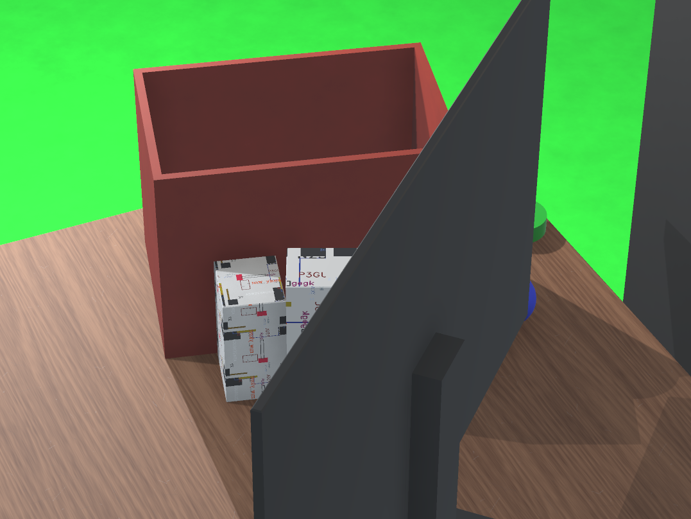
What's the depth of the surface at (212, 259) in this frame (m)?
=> 2.01 metres.
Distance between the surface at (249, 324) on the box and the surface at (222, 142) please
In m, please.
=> 0.27 metres.
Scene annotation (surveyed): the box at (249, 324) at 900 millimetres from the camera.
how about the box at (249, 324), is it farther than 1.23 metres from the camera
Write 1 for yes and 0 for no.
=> 0
